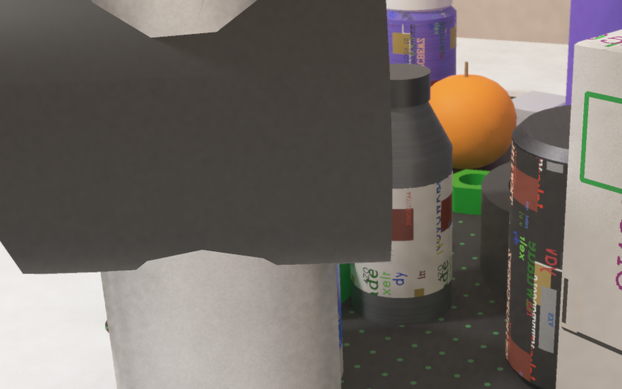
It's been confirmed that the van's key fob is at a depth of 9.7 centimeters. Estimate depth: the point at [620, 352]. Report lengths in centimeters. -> 29.8
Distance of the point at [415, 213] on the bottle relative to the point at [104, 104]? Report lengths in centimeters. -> 24.9
